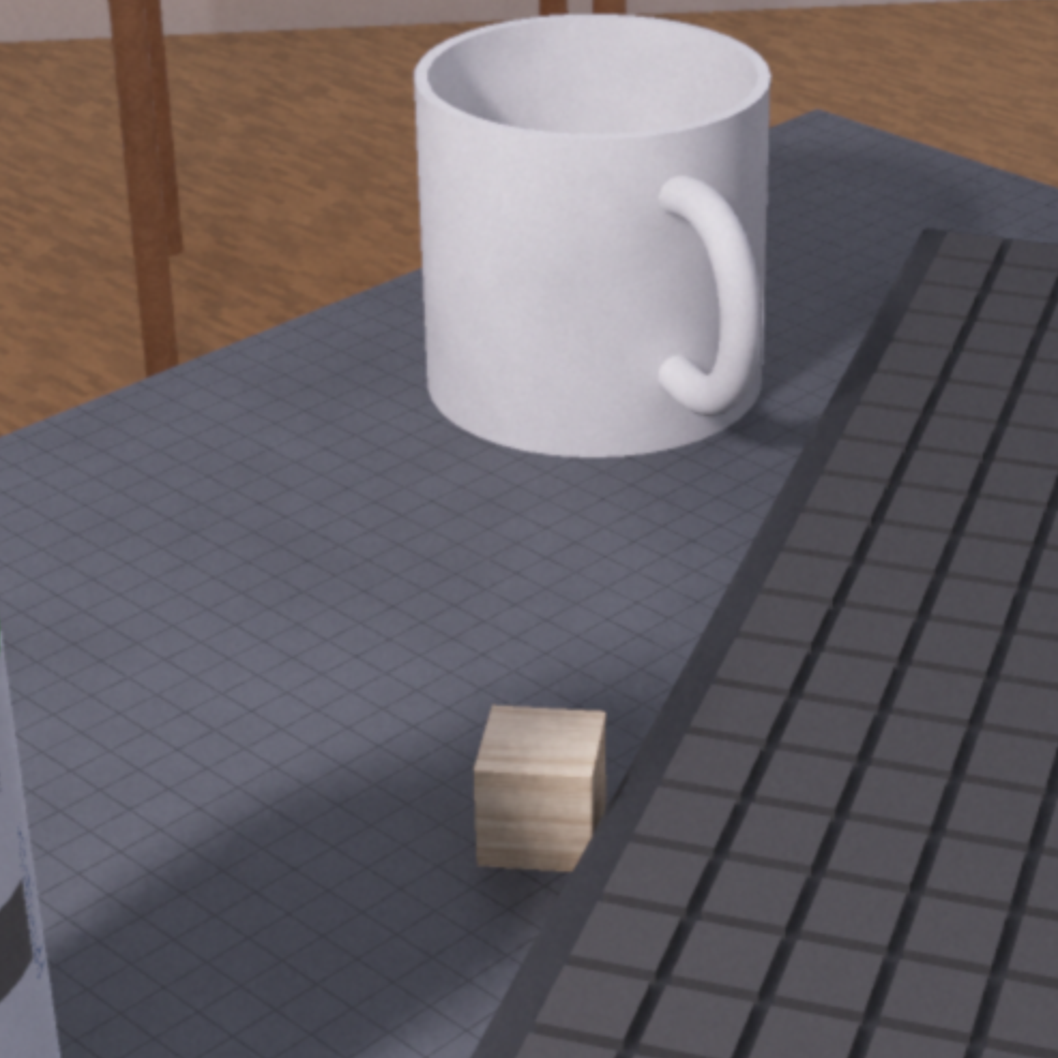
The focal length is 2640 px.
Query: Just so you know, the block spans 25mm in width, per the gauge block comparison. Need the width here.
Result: 25mm
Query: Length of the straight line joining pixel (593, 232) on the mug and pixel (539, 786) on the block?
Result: 175mm
